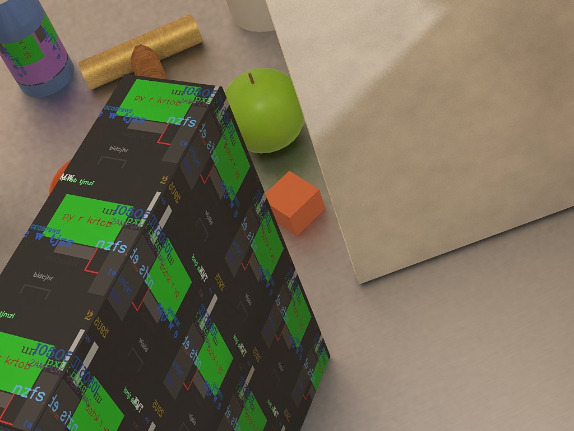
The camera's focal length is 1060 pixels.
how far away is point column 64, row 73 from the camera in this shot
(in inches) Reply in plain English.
37.9 inches or so.
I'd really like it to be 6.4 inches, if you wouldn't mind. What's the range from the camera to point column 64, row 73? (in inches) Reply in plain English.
Estimated at 37.9 inches.
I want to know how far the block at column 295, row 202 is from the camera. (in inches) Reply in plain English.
The camera is 31.1 inches from the block at column 295, row 202.
